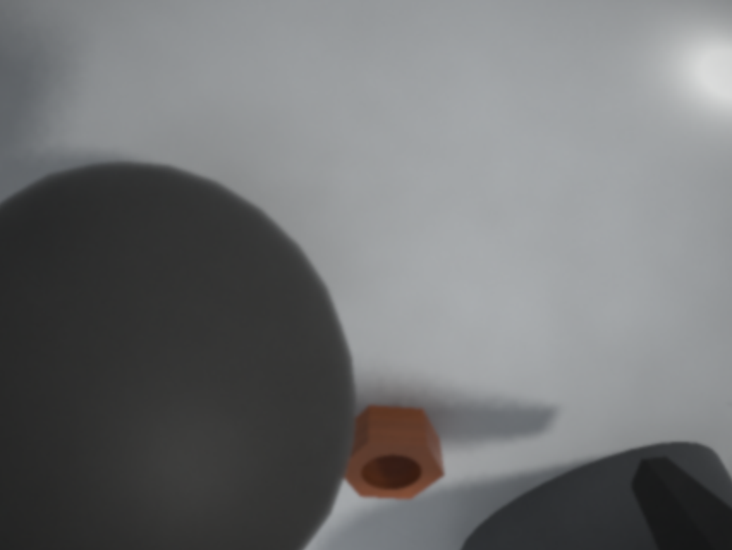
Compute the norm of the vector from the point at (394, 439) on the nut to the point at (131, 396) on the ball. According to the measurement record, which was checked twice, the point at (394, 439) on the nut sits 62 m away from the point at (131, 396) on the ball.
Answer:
About 62 mm, going by the photo. Is 62 m a typo?
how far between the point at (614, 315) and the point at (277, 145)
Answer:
67 mm
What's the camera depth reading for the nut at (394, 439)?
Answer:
80 mm
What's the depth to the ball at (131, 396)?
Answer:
26 mm
